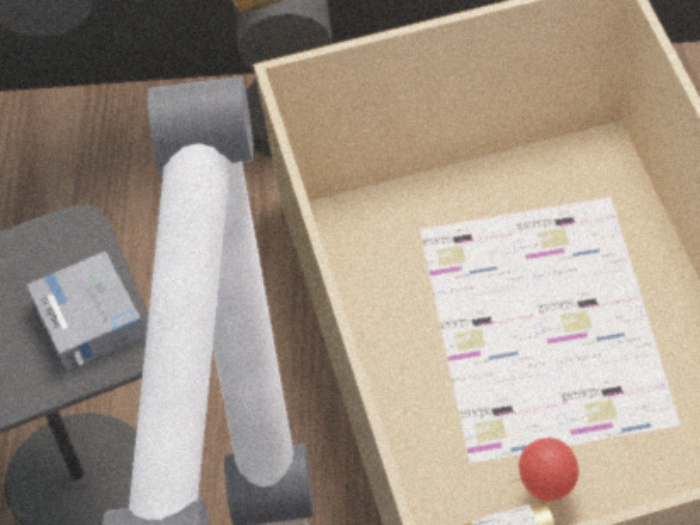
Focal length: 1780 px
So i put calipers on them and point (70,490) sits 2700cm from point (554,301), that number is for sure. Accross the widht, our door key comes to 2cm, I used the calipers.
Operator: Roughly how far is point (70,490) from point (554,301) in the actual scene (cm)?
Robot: 2700cm can't be right. It looks like about 52cm.
